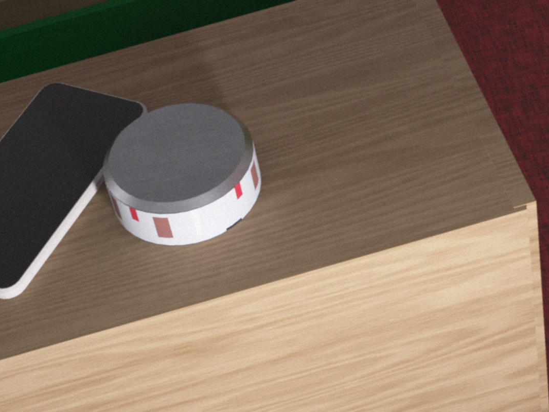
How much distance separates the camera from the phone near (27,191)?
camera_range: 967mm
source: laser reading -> 967mm
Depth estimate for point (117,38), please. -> about 1165mm
